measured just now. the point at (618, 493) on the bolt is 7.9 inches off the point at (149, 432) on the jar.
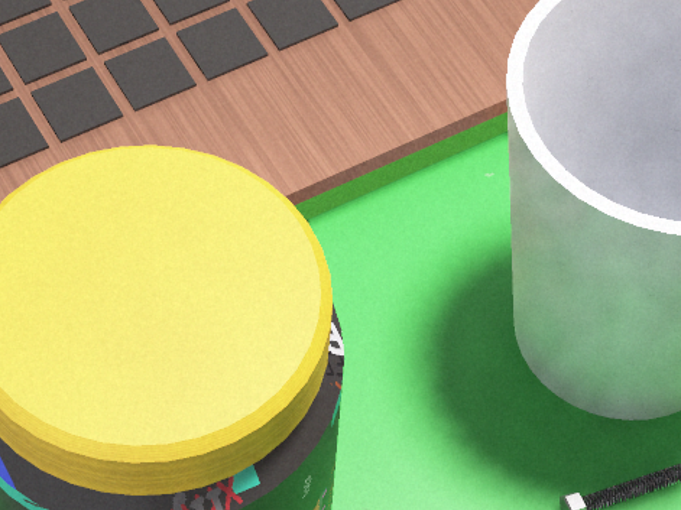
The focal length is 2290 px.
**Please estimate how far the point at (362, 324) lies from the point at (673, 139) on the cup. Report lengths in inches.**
4.1 inches

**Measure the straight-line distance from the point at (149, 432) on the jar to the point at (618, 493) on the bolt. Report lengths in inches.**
7.9 inches

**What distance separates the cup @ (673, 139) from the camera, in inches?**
25.8 inches

